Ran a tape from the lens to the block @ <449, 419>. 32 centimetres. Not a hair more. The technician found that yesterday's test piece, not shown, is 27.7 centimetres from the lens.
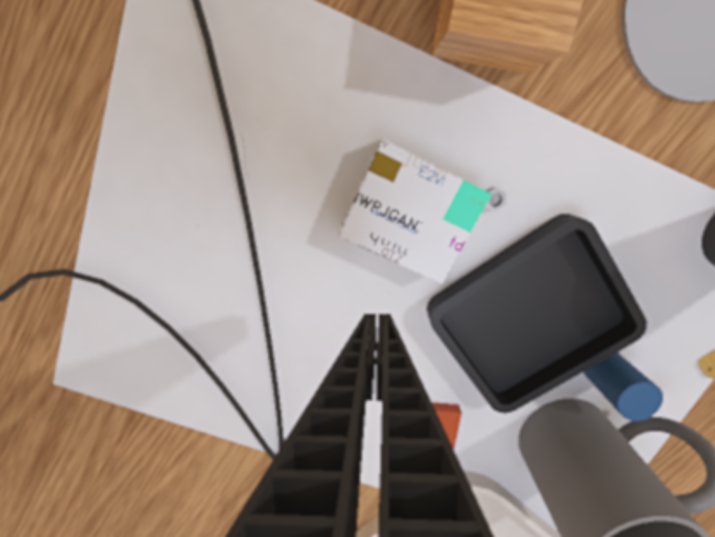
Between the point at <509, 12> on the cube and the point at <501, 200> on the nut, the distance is 11.6 centimetres.
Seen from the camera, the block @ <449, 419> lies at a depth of 32 centimetres.
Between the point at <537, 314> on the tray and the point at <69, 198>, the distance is 35.1 centimetres.
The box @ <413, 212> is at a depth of 25.4 centimetres.
